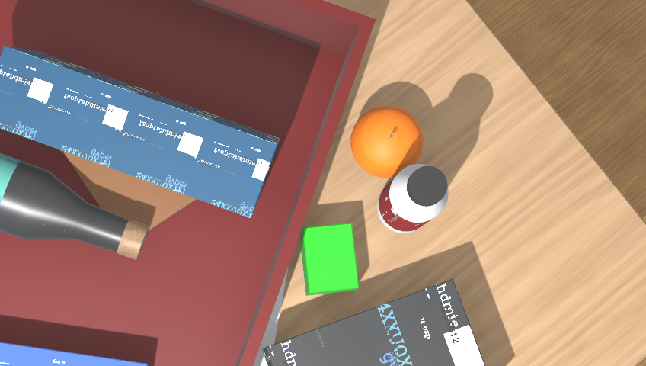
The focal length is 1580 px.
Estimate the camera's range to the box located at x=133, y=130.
118.1 centimeters or so.
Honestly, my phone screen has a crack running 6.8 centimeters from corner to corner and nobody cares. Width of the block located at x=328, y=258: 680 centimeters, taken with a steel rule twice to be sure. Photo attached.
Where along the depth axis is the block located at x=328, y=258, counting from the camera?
The camera is 130.3 centimeters from the block located at x=328, y=258.
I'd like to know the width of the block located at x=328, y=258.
Roughly 4.4 centimeters. The 680 centimeters figure must have the wrong number or unit.
